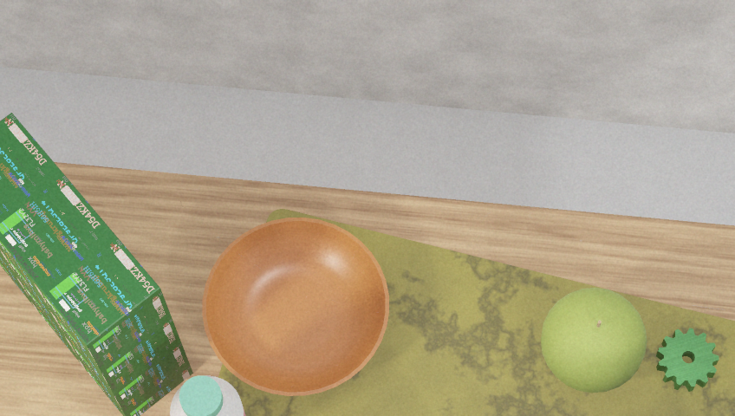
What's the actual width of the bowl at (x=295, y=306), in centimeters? 14 cm
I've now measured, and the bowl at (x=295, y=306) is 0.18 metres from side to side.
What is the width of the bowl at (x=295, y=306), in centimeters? 18 cm
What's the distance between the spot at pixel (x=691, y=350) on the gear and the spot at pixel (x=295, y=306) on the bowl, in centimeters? 39 cm
